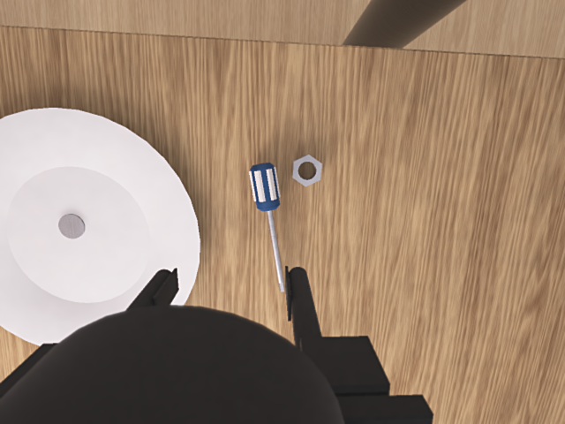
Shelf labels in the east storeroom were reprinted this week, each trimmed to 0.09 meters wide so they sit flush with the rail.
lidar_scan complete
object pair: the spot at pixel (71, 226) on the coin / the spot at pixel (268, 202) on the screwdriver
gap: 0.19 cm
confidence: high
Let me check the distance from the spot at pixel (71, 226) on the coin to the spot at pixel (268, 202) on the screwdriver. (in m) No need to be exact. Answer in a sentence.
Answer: About 0.19 meters, going by the photo. Is 0.19 cm a typo?
